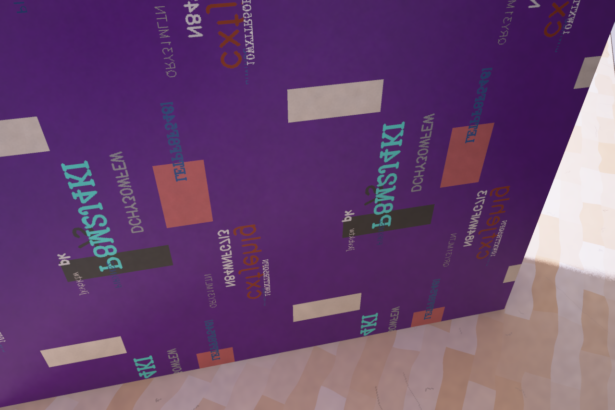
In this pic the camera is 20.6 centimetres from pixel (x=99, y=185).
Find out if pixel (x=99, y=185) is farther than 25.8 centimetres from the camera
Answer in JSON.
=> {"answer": false}
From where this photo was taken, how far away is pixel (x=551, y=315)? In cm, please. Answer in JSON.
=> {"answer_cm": 32.8}
